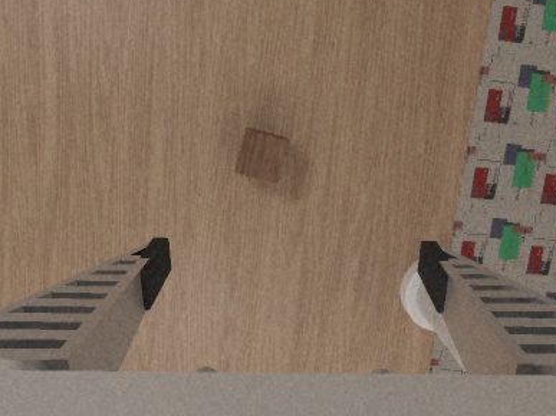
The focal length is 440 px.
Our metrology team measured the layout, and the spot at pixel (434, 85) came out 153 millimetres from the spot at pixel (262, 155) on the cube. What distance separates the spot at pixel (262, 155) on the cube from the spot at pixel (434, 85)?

153 millimetres

